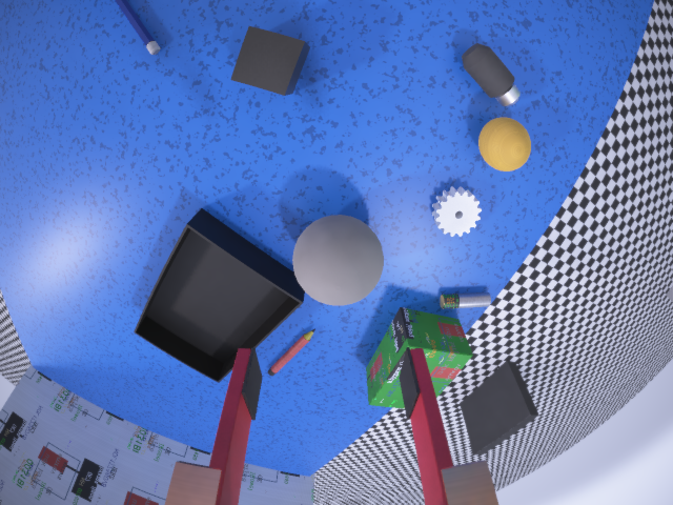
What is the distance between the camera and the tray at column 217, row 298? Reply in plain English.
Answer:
The distance from the camera to the tray at column 217, row 298 is 290 mm.
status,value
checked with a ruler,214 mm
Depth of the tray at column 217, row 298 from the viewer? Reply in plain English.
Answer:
The camera sees the tray at column 217, row 298 at a depth of 214 mm.
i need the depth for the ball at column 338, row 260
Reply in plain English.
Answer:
Relative to the camera, the ball at column 338, row 260 sits at a depth of 145 mm.
